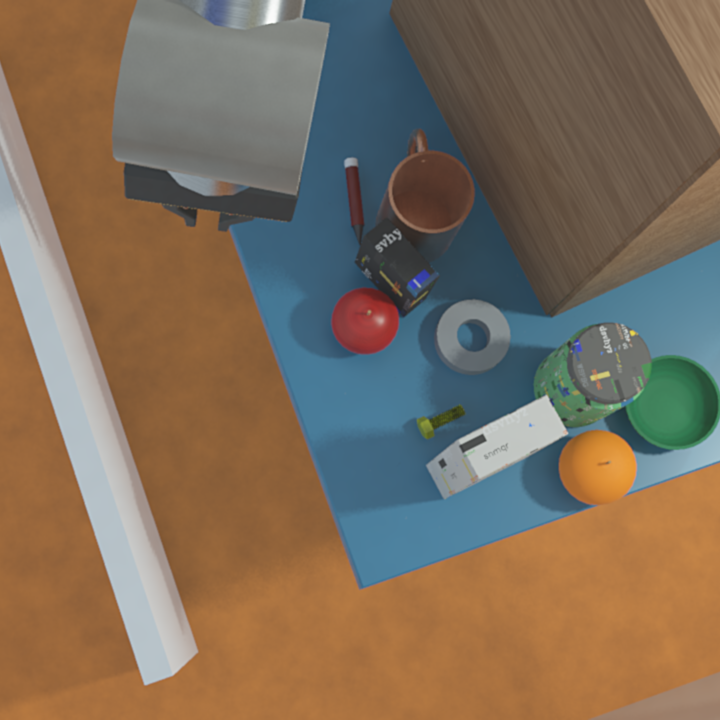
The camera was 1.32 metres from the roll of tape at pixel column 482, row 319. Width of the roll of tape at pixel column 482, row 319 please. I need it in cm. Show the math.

Depth ≈ 132.0 cm (your figure)
Opposite edges: (445, 363), (498, 310)
Span in the image = √((498 - 445)² + (363 - 310)²) = 75 px
Focal length ≈ 1400 px
True span = depth × span in the image / focal length = 132.0 × 75 / 1400 = 7.1 cm
